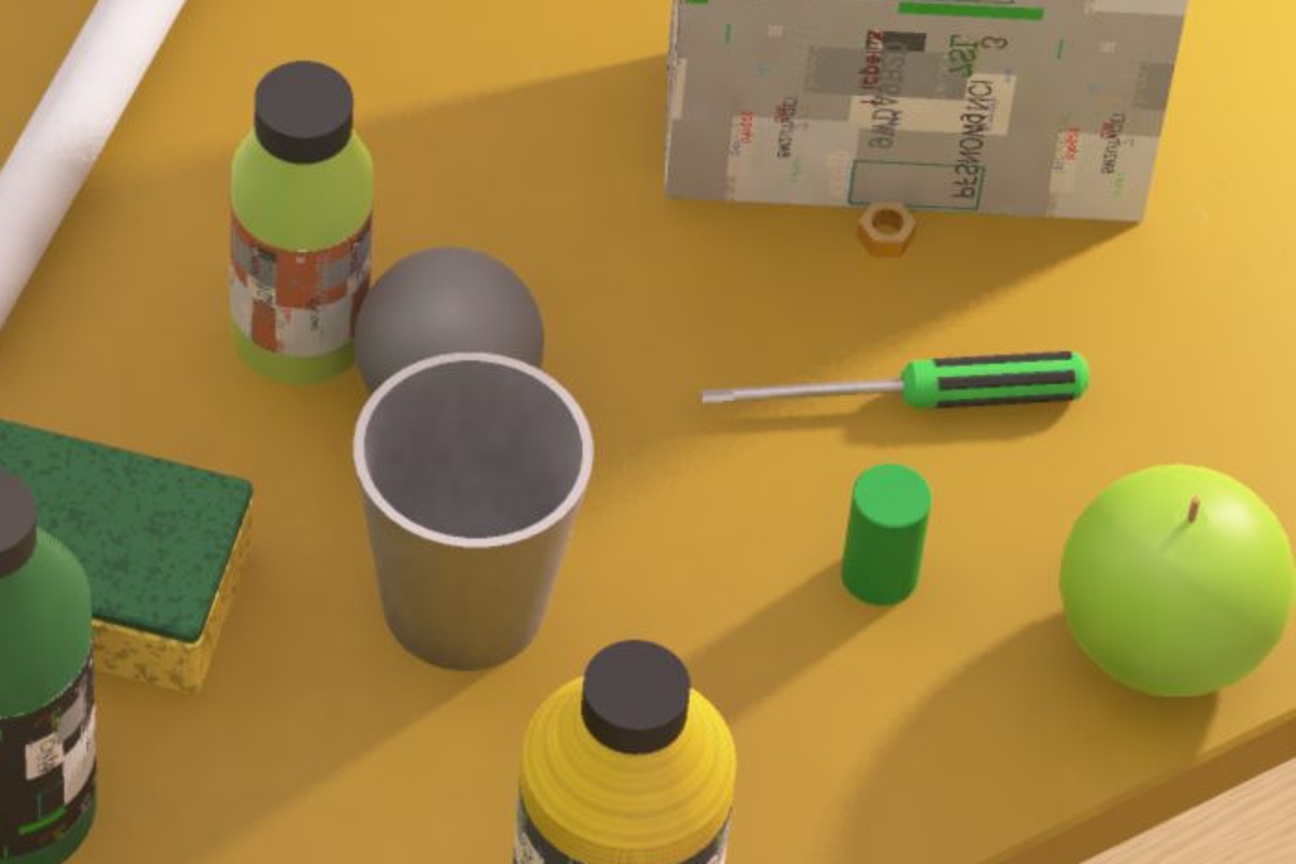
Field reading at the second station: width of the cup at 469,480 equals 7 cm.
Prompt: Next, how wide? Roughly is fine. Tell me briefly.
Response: 7 cm wide.

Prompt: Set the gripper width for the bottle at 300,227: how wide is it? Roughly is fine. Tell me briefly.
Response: 4 cm

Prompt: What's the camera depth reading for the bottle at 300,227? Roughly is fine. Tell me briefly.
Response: Depth: 182 cm.

